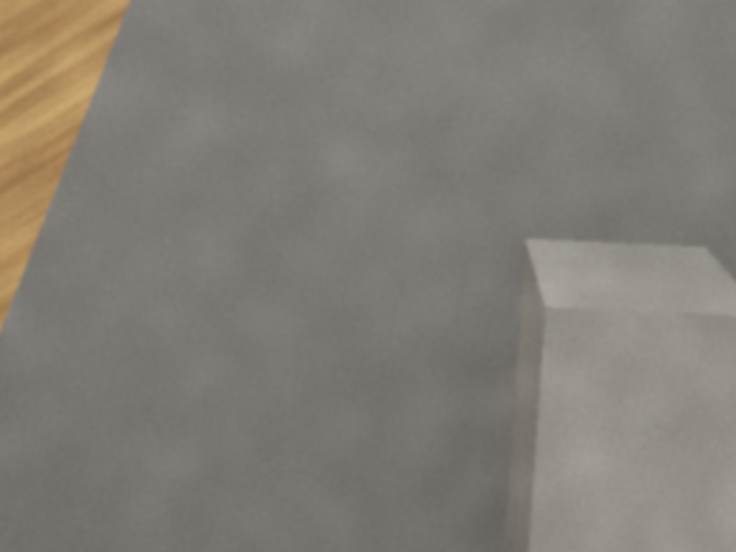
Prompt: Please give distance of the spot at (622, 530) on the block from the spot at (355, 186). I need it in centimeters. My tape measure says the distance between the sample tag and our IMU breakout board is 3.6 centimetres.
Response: 7.6 cm

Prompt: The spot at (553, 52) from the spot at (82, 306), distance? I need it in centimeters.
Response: 9.3 cm

